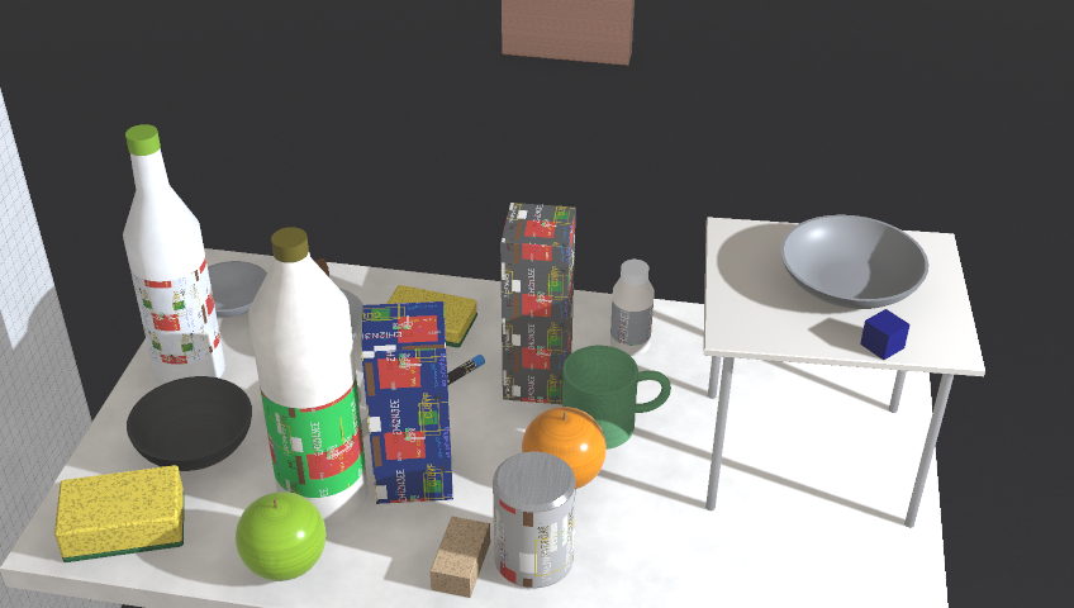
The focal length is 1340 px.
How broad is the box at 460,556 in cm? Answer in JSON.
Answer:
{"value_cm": 4.3}
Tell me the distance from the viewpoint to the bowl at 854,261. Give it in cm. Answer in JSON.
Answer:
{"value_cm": 126.1}
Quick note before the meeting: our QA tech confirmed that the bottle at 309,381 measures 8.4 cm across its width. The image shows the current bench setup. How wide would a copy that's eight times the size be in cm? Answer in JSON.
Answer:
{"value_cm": 67.2}
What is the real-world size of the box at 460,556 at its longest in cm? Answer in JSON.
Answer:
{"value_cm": 7.2}
